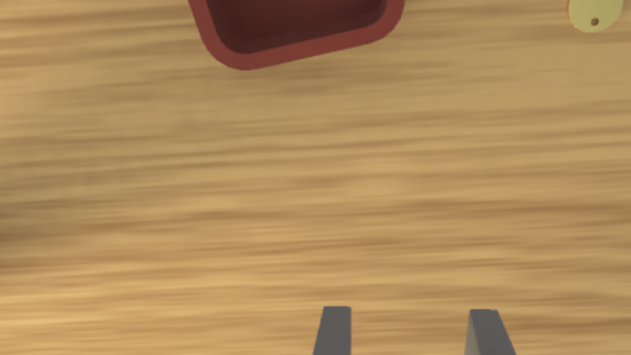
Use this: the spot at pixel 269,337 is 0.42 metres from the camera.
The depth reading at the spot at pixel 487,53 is 0.324 metres.
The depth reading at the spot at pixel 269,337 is 0.42 metres.
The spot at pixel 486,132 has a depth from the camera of 0.344 metres.
